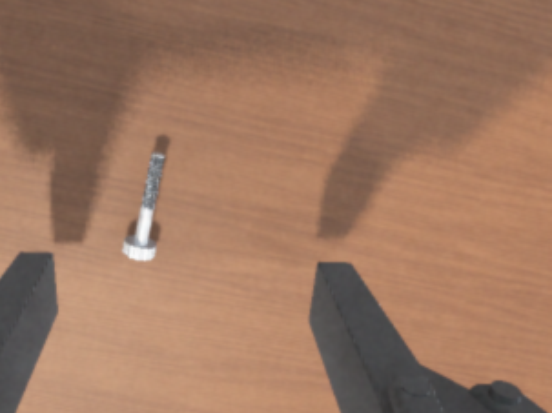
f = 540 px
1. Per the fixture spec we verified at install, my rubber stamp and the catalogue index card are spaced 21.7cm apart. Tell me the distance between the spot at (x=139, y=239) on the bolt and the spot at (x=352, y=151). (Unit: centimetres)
6.5
